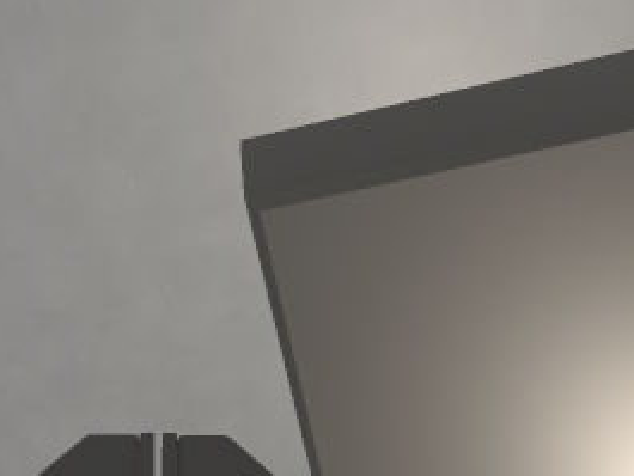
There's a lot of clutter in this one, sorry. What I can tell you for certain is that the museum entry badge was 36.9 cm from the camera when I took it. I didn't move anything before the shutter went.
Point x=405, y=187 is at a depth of 16.4 cm.
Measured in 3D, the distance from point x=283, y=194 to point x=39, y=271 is 87.3 cm.
